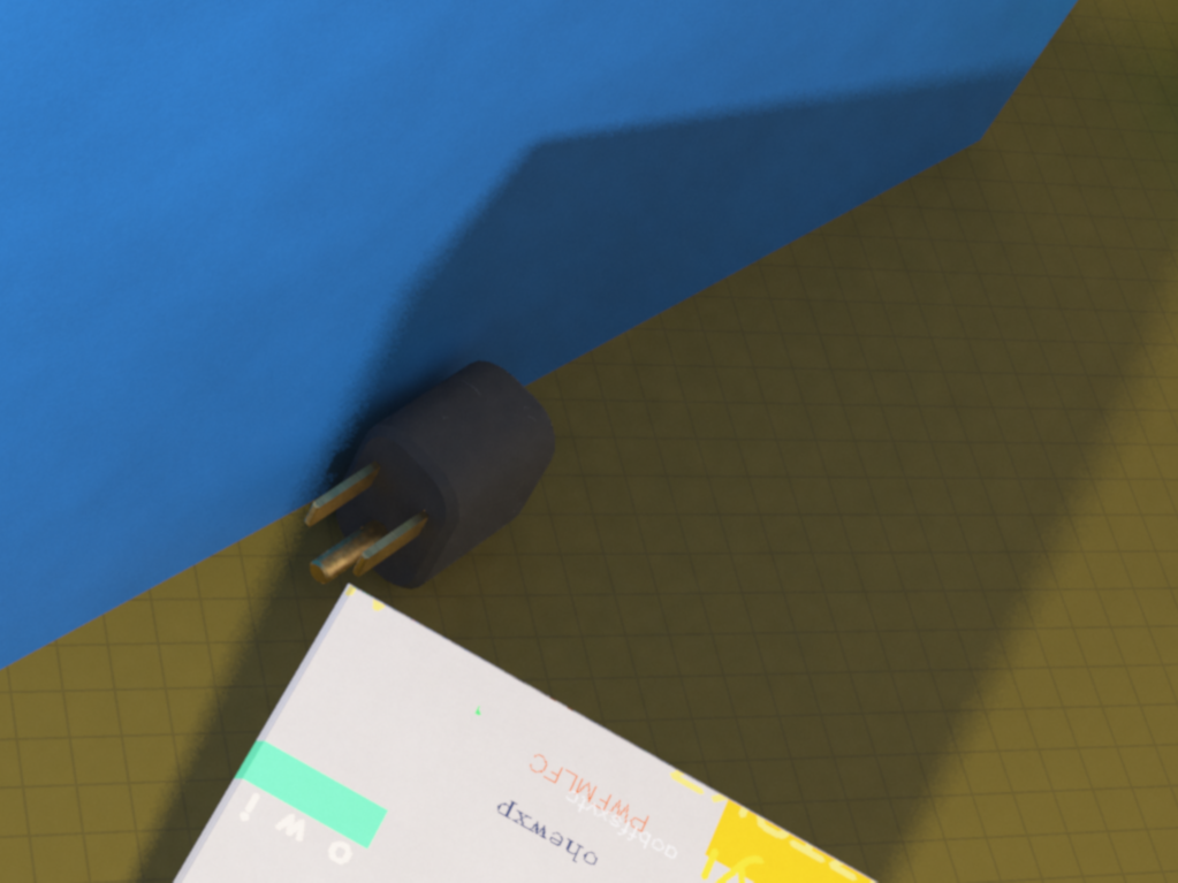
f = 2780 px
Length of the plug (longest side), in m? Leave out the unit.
0.051

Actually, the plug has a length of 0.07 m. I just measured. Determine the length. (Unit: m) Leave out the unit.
0.07

